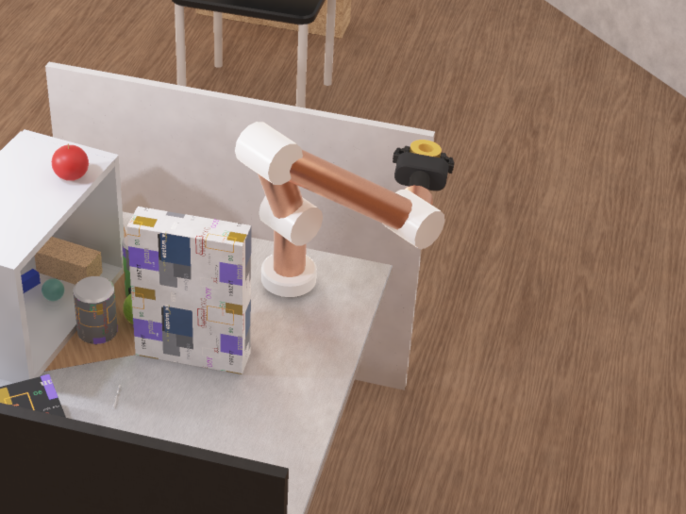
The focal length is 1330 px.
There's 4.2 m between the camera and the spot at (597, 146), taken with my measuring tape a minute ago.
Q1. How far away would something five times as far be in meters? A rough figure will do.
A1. 21 m

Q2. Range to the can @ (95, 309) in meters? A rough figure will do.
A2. 2.4 m

